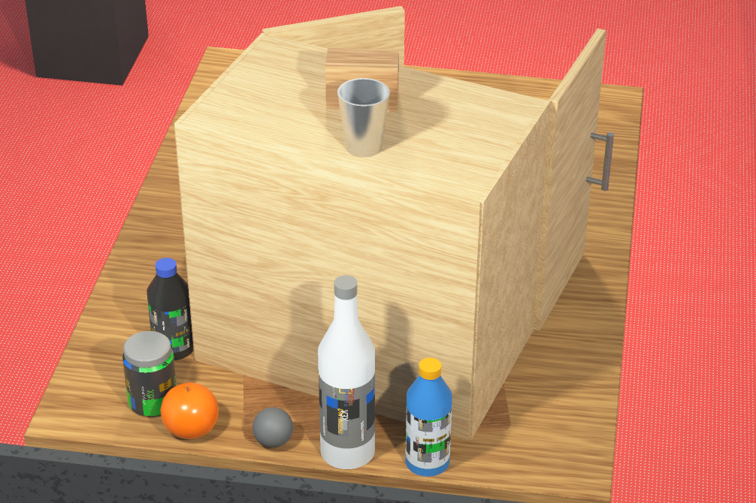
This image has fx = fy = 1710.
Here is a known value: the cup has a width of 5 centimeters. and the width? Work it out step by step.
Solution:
Actual size = 5.0 cm (as stated)
So the width is 5.0 cm.
